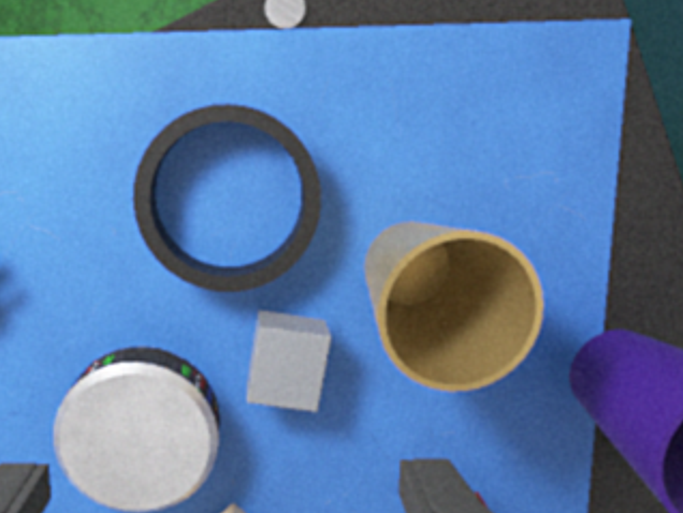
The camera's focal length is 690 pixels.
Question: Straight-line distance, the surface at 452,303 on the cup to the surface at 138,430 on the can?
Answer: 0.173 m.

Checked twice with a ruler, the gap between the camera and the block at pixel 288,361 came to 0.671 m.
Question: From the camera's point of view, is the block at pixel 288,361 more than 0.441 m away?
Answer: Yep.

